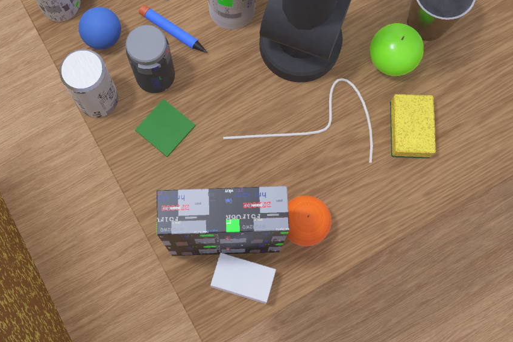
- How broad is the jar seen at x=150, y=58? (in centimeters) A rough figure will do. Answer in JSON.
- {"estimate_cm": 6}
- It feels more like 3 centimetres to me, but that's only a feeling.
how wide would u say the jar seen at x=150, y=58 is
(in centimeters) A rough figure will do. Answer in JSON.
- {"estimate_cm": 6}
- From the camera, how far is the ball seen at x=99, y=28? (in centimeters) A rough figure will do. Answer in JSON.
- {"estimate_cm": 107}
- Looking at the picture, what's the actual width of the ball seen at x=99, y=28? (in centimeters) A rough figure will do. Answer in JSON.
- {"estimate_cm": 6}
